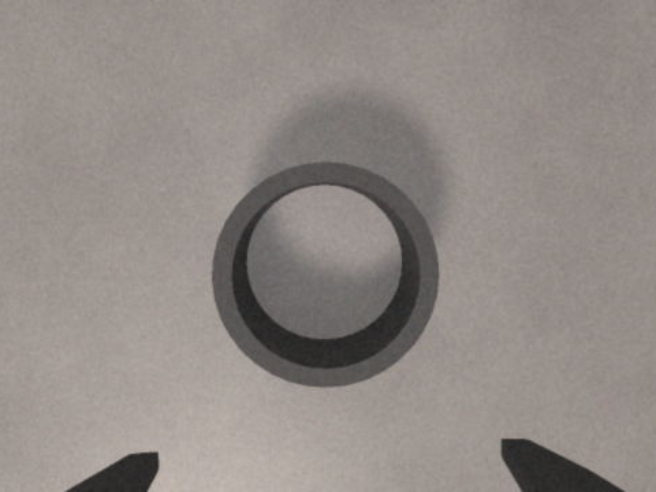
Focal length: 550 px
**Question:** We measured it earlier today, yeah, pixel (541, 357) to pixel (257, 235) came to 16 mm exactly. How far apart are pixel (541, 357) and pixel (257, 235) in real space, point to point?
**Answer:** Roughly 15.6 cm. The 16 mm figure must have the wrong number or unit.

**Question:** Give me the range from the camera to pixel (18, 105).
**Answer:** 25.9 cm.

